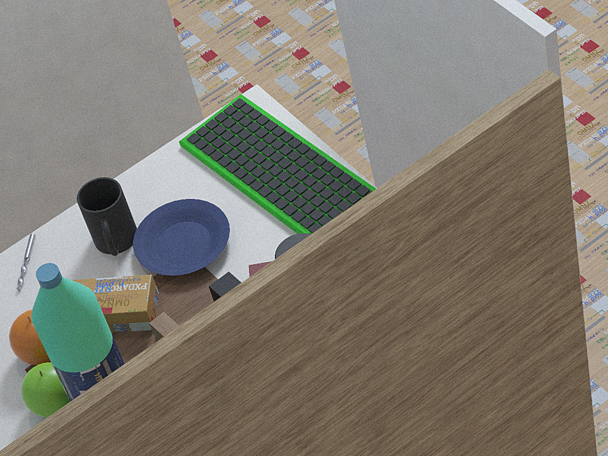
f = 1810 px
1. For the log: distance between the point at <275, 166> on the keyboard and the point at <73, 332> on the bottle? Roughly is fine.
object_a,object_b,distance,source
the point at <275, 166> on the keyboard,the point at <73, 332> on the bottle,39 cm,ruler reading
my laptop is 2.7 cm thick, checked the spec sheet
Straight line: 39 cm.
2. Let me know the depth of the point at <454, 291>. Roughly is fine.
The depth is 153 cm.
